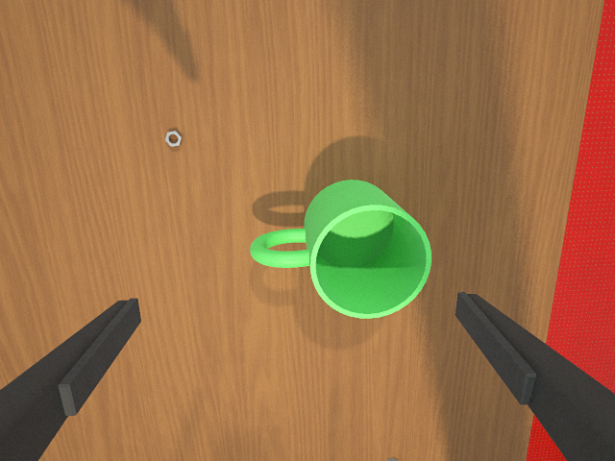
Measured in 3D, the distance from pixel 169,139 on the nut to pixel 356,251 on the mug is 15.5 cm.
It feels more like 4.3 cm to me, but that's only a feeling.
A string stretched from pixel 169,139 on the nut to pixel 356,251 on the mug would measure 15.5 cm.
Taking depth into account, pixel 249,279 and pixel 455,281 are 16.4 cm apart.
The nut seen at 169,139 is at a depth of 27.2 cm.
